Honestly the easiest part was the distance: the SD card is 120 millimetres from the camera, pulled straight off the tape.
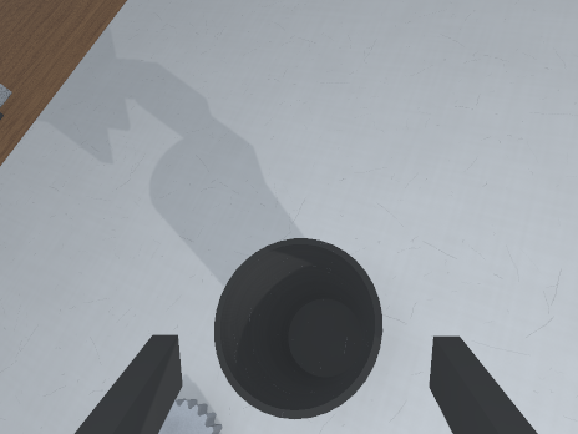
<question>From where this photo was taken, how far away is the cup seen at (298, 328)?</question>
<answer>216 millimetres</answer>
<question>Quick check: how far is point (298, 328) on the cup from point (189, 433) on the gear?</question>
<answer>86 millimetres</answer>
